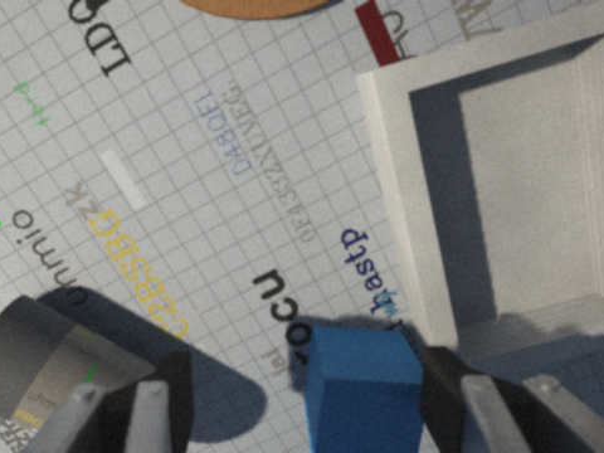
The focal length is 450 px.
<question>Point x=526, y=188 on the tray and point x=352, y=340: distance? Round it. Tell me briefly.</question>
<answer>The vector from point x=526, y=188 on the tray to point x=352, y=340 has a length of 7 cm.</answer>
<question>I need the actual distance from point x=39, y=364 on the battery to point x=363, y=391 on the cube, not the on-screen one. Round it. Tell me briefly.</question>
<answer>The distance from point x=39, y=364 on the battery to point x=363, y=391 on the cube is 9 cm.</answer>
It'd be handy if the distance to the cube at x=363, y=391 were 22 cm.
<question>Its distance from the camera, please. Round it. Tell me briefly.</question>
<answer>The cube at x=363, y=391 sits 13 cm from the camera.</answer>
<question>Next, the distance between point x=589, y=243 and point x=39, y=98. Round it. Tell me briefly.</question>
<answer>The Euclidean distance from point x=589, y=243 to point x=39, y=98 measures 18 cm.</answer>
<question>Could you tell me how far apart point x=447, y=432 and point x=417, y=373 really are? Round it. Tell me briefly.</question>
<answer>Measured in 3D, the distance from point x=447, y=432 to point x=417, y=373 is 3 cm.</answer>
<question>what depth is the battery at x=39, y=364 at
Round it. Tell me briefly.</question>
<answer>The range from the camera to the battery at x=39, y=364 is 12 cm.</answer>
